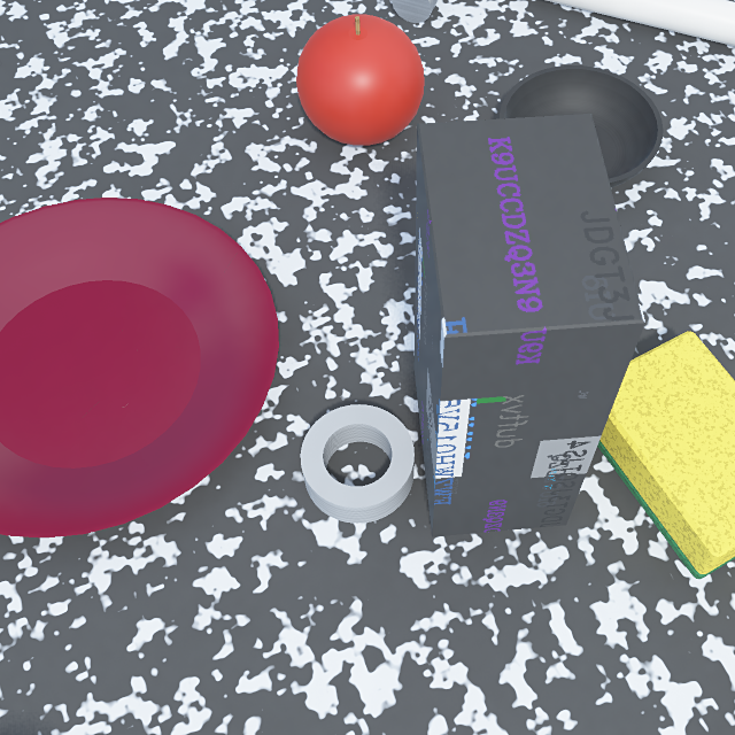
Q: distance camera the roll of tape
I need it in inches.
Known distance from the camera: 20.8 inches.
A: 20.8 inches
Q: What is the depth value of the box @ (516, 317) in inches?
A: approximately 13.5 inches
